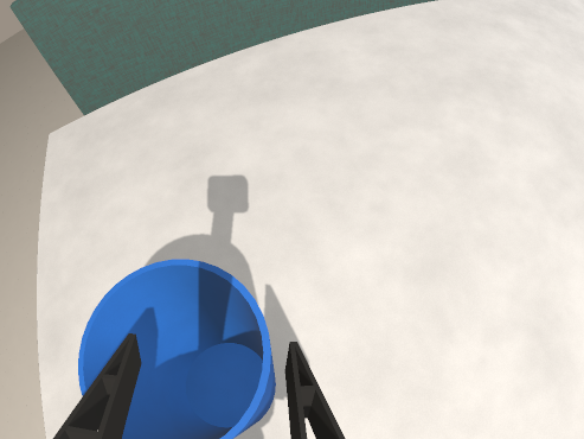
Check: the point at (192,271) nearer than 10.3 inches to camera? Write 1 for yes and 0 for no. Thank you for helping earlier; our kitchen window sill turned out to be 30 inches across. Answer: 1.
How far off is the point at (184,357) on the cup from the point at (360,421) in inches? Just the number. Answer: 4.6
